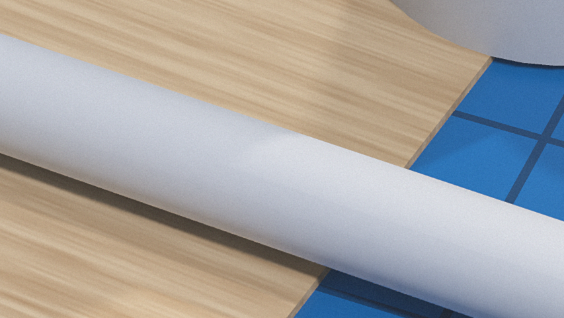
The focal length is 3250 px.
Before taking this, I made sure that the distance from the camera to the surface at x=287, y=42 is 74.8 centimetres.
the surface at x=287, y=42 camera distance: 74.8 centimetres.
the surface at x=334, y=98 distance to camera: 73.3 centimetres.
